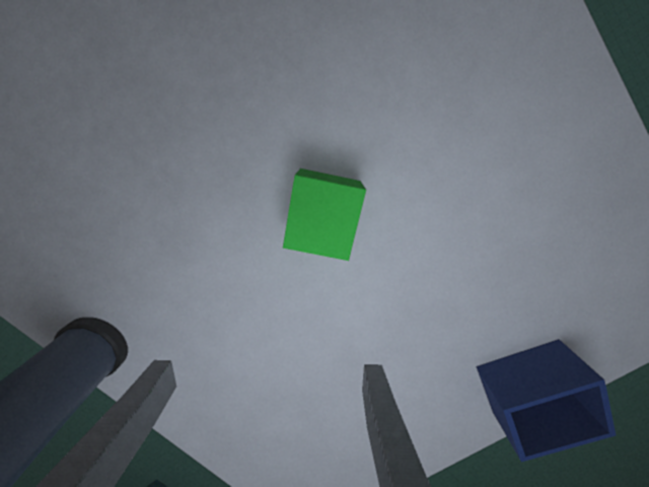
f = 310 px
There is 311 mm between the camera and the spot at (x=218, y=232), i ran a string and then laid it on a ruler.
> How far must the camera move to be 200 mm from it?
111 mm.
